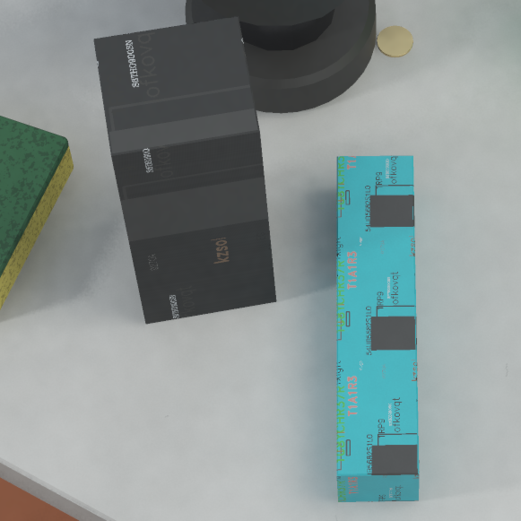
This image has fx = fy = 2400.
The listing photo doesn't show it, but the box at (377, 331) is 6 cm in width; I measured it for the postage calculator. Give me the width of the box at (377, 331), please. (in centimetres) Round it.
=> 6 cm
